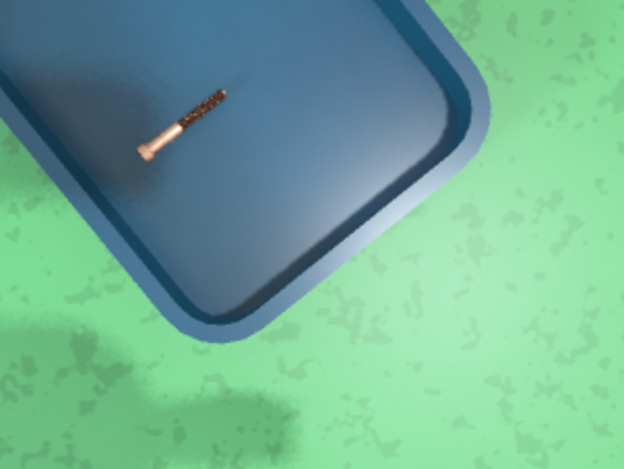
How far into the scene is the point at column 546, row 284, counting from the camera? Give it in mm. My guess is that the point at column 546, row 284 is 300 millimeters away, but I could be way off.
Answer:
About 326 millimeters
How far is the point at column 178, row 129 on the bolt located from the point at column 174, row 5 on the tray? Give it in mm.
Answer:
About 45 millimeters
